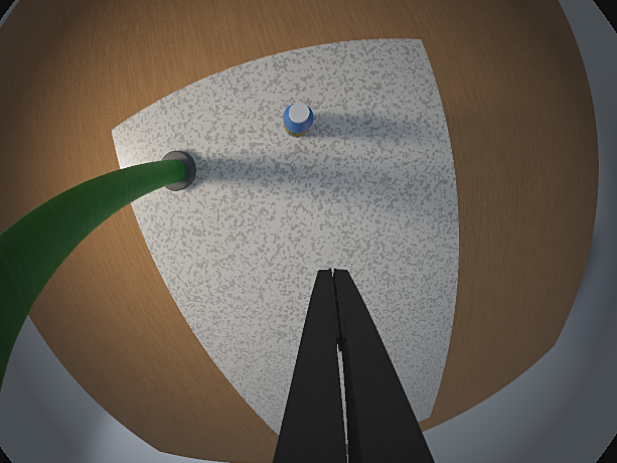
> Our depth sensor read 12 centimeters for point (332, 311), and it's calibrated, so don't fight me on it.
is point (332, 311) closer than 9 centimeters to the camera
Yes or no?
no
